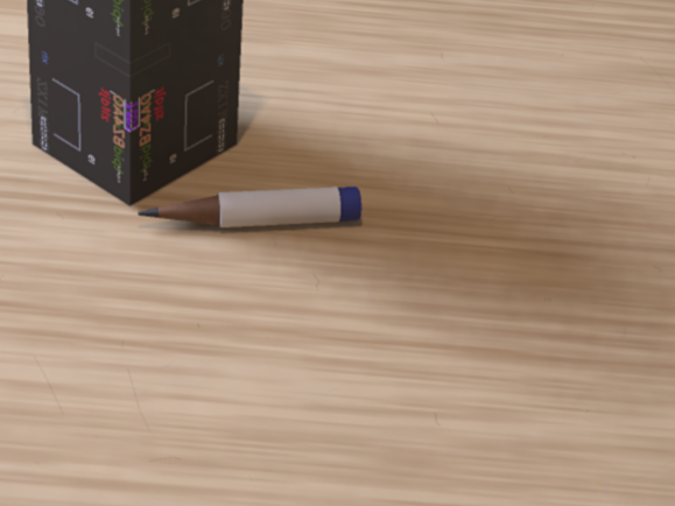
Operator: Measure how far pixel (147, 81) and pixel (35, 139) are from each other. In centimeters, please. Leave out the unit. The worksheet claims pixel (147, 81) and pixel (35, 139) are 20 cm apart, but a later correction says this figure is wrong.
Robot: 9.1
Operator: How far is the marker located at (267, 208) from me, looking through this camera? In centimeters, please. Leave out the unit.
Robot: 90.9
